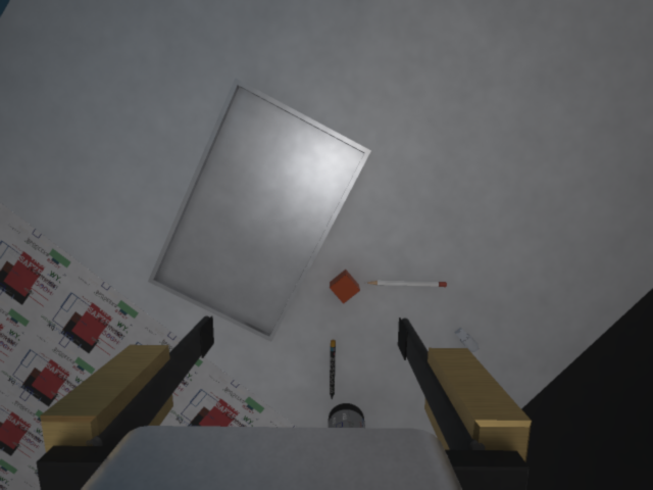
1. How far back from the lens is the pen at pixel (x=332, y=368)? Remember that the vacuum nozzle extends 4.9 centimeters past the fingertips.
approx. 48.3 centimeters
